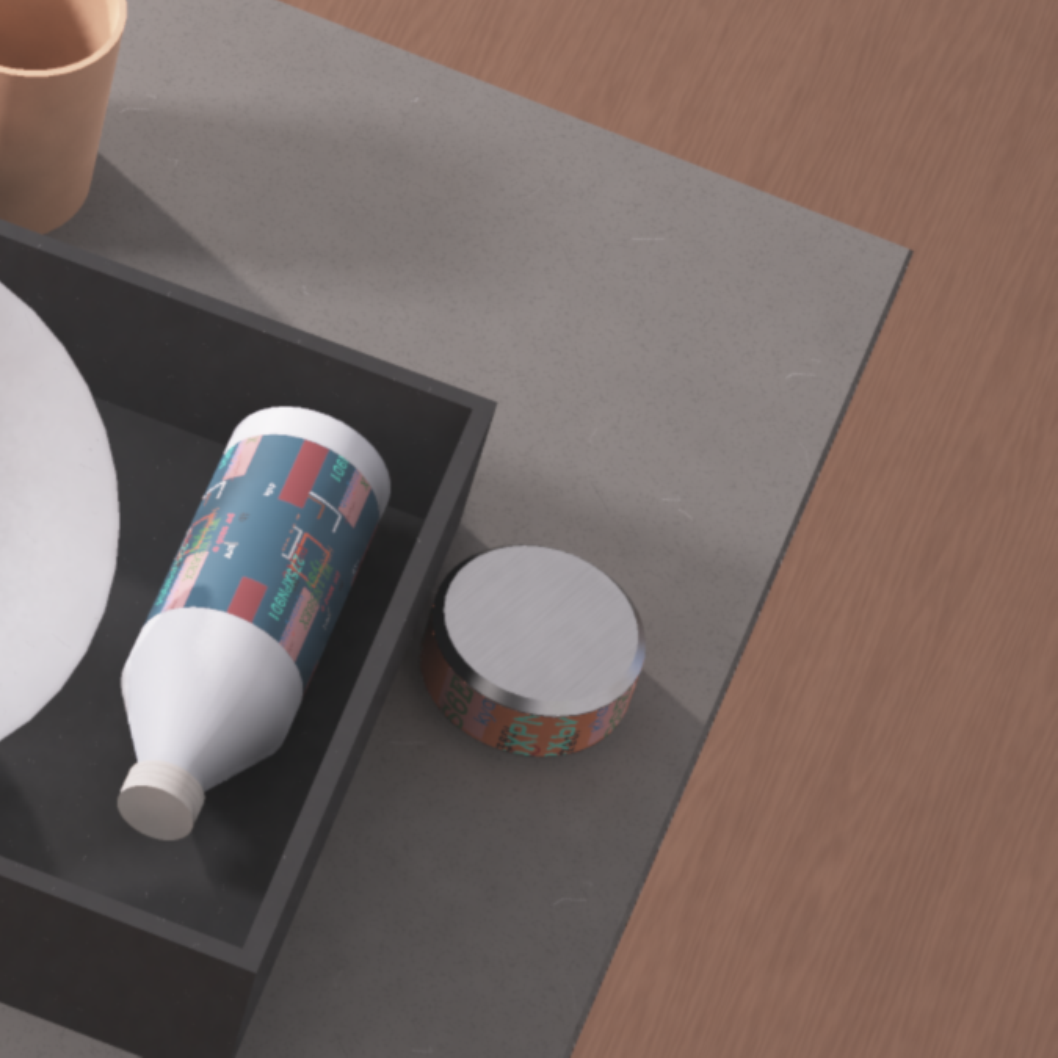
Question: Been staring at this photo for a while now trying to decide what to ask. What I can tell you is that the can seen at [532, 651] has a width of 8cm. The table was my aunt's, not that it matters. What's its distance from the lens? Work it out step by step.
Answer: True span ≈ 8.0 cm (your figure)
Endpoints: (430, 617), (633, 684)
Apparent span = √((633 − 430)² + (684 − 617)²) = 214 px
Focal length ≈ 5410 px
Depth = focal length × true span ÷ apparent span = 5410 × 8.0 ÷ 214 = 202.2 cm
